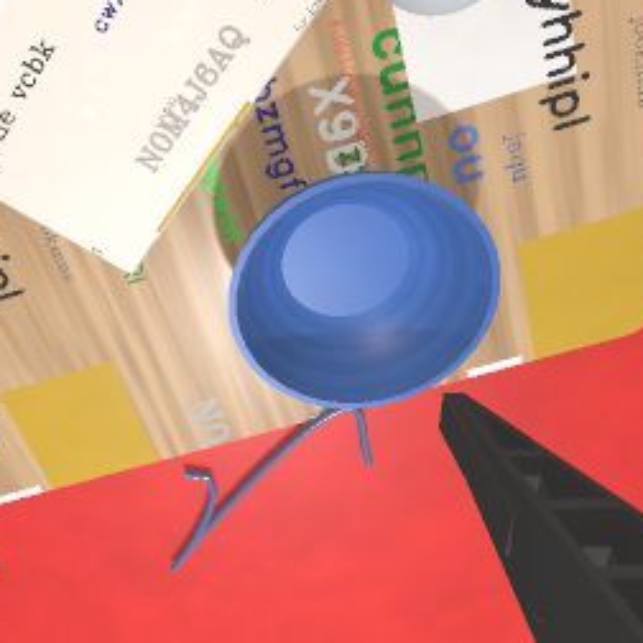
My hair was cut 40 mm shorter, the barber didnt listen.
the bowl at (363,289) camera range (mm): 262
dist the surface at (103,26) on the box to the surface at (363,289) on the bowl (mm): 152
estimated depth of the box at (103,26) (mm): 151
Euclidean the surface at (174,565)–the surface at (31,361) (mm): 142
